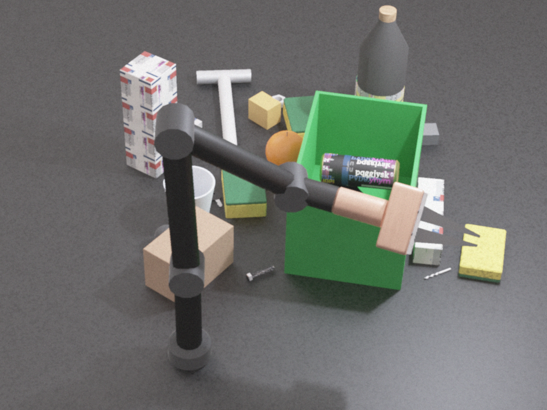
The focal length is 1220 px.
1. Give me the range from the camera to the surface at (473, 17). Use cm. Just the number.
269
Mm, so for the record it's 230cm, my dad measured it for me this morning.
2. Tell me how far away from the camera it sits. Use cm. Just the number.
230
